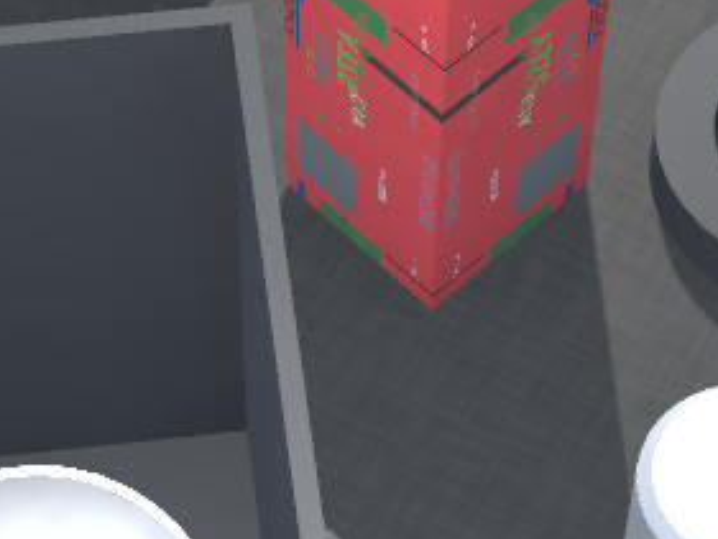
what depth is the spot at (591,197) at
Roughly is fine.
111 cm

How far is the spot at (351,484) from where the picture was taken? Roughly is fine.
105 cm

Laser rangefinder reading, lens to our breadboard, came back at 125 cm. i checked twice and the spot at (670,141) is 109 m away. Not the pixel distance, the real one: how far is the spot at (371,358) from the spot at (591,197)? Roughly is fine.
10 cm

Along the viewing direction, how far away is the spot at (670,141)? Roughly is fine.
I think there's been a mix-up: it looks like 109 cm, not 109 m.

